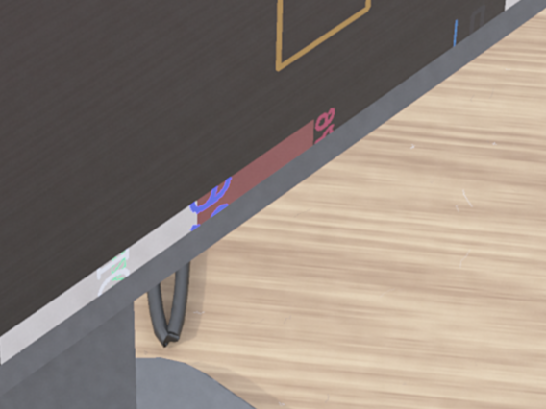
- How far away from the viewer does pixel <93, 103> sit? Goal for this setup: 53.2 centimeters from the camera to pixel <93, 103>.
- 58.6 centimeters
